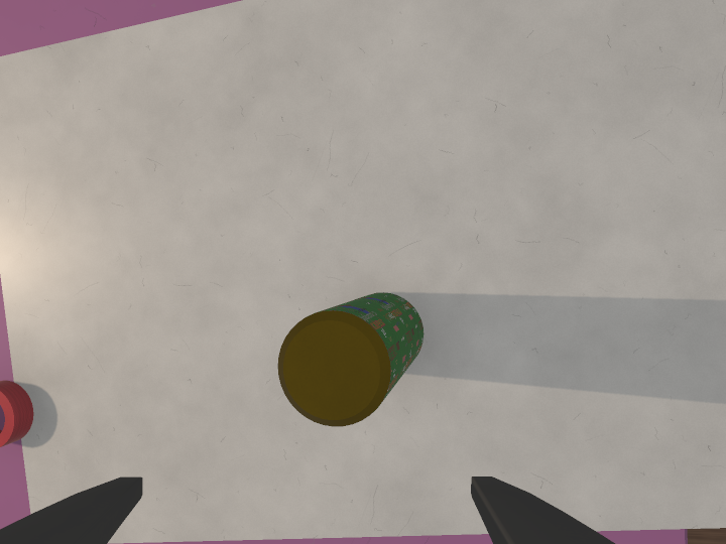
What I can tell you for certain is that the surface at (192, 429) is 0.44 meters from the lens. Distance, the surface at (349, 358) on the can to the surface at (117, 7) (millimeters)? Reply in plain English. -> The direct distance between the surface at (349, 358) on the can and the surface at (117, 7) works out to 334 mm.
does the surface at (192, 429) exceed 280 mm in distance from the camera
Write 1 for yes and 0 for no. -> 1
